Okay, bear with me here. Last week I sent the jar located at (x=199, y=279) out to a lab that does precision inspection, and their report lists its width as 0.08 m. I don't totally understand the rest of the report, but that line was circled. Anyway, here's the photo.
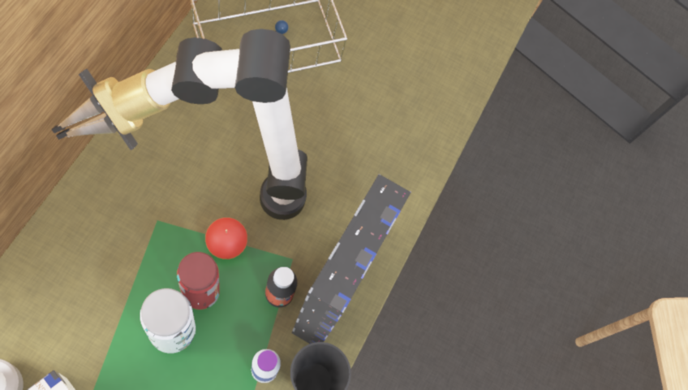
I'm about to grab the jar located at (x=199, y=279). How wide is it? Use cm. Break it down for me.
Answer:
Physical size ≈ 8.0 cm, as given
There's nothing to calculate: the width is 8.0 cm.
